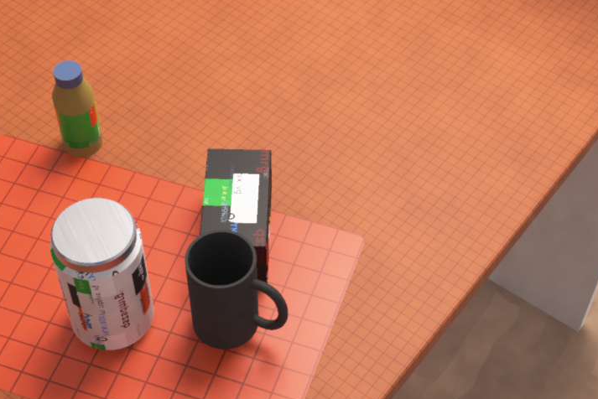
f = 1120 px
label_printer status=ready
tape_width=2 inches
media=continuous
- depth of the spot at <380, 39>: 55 inches.
